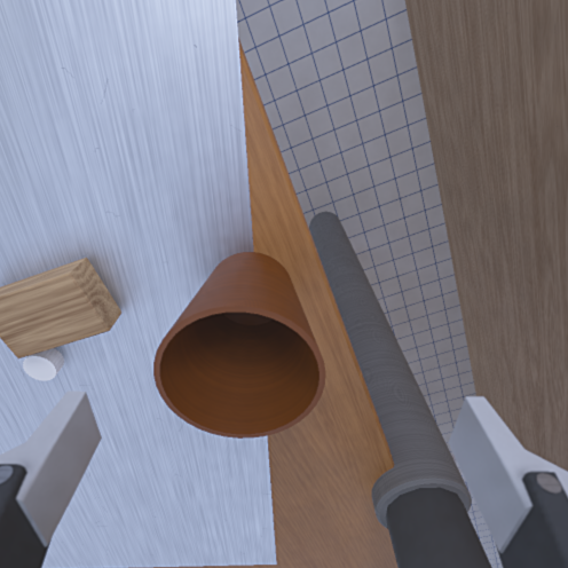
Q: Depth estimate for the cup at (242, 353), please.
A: 24.6cm
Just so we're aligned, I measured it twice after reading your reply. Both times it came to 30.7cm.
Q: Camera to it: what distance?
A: 30.7cm
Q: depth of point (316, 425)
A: 40.5cm
